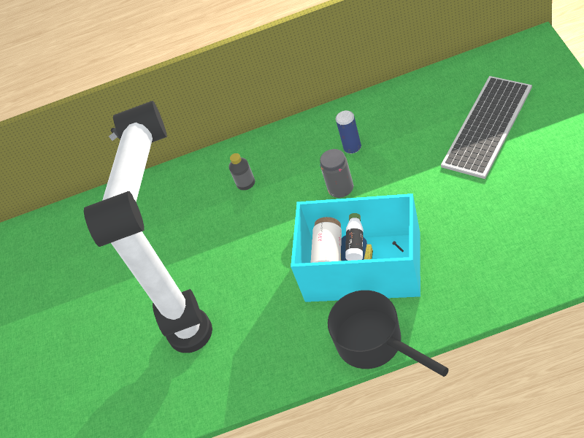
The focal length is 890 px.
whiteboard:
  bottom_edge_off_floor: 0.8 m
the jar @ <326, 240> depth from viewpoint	2.2 m
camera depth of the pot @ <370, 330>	2.2 m
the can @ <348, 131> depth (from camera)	2.5 m
